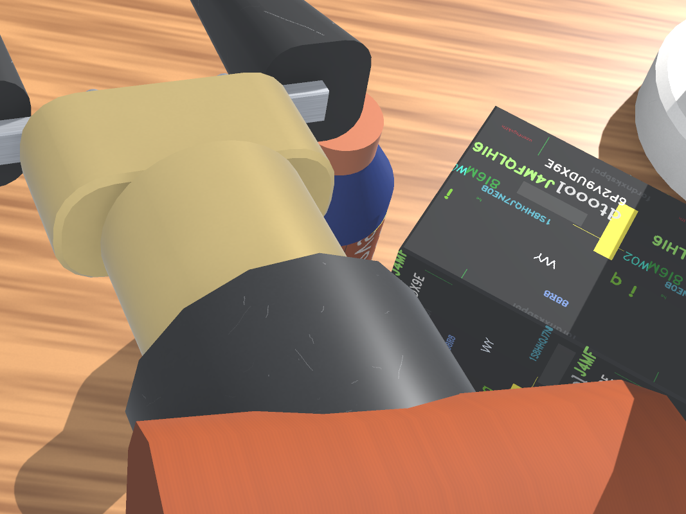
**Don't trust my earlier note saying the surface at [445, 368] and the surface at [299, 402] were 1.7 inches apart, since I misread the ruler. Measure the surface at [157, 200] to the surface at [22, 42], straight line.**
12.5 inches.

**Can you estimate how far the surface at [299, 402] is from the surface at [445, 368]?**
1.3 inches.

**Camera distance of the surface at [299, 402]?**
10.5 inches.

